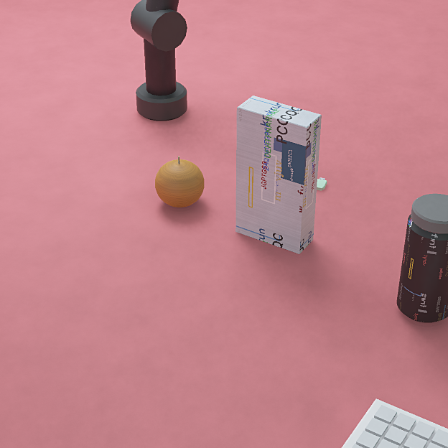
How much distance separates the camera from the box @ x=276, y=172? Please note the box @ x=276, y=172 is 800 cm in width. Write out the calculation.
800 cm can't be right, so I'll go by the picture.
Real span ≈ 9.4 cm
Opposite edges: (236, 172), (316, 177)
Span in pixels = √((316 − 236)² + (177 − 172)²) = 80 px
Focal length ≈ 930 px
Distance from the camera = focal length × real span ÷ span in pixels = 930 × 9.4 ÷ 80 = 109.3 cm
